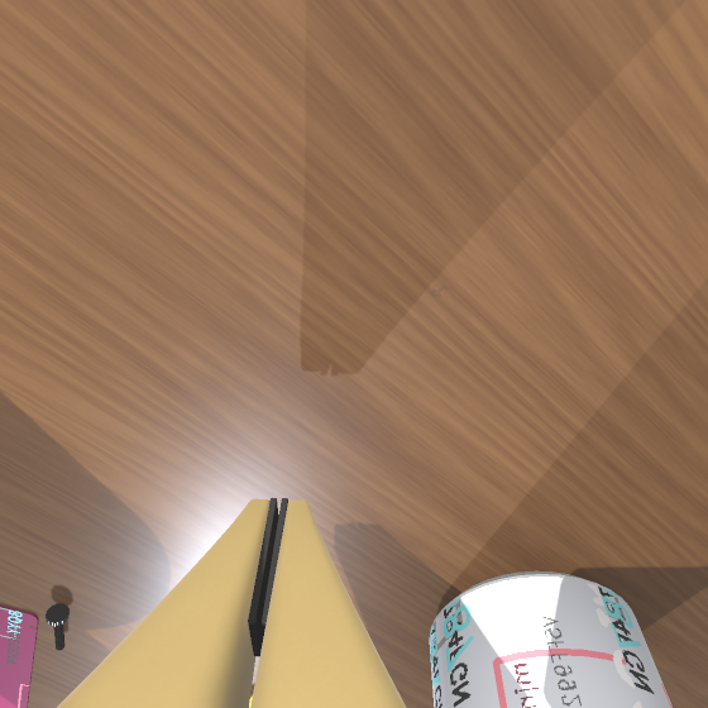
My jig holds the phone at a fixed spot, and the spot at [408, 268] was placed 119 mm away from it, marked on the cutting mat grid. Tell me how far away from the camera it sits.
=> 119 mm
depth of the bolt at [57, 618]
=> about 185 mm
